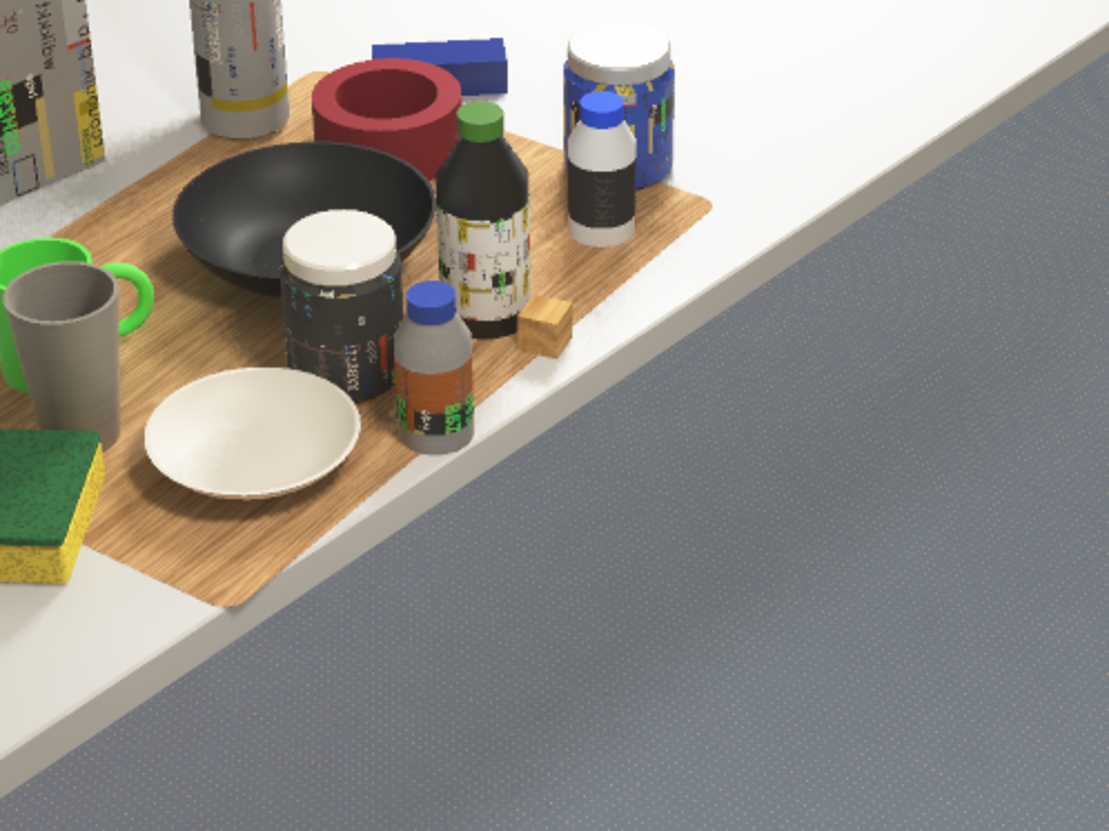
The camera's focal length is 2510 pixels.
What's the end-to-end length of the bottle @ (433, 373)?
Along its longest axis, the bottle @ (433, 373) measures 0.11 m.
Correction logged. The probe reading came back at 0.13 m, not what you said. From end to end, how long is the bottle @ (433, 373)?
The overall length of the bottle @ (433, 373) works out to 0.13 m.
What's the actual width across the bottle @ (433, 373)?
The bottle @ (433, 373) has a width of 0.05 m.
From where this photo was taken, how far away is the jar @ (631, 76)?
Seen from the camera, the jar @ (631, 76) lies at a depth of 2.08 m.
